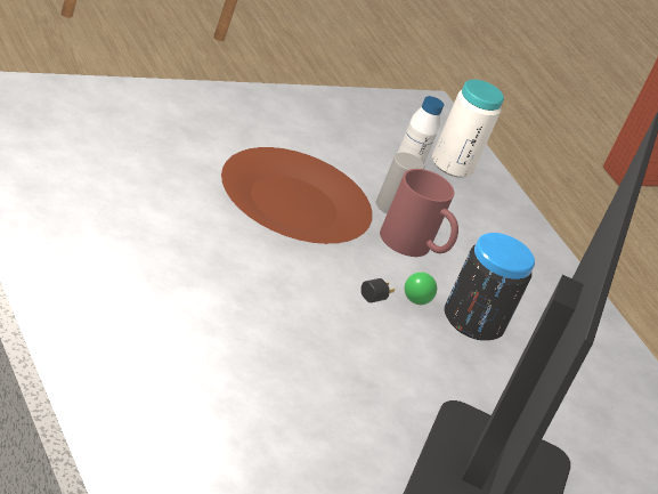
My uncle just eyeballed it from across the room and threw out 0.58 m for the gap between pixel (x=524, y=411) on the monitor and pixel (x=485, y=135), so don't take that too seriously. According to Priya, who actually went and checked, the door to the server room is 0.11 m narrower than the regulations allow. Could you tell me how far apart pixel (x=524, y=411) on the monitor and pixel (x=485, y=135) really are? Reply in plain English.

Going straight from pixel (x=524, y=411) on the monitor to pixel (x=485, y=135) covers 0.68 m.

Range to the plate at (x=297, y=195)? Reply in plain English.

The camera is separated from the plate at (x=297, y=195) by 2.21 m.

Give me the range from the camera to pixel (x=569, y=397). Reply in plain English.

The z-distance from the camera to pixel (x=569, y=397) is 2.05 m.

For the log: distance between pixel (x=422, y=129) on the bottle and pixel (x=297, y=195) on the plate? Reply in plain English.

The segment joining pixel (x=422, y=129) on the bottle and pixel (x=297, y=195) on the plate has a length of 0.24 m.

